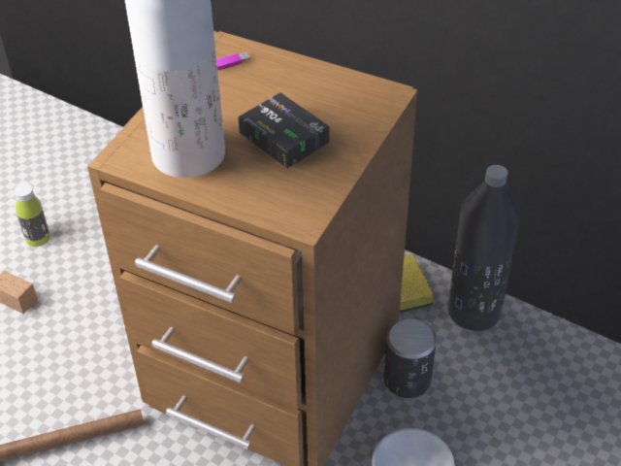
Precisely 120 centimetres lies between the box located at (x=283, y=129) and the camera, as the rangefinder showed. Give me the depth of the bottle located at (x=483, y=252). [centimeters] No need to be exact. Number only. 151
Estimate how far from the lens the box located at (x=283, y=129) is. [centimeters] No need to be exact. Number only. 120
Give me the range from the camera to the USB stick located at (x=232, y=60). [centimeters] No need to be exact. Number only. 133
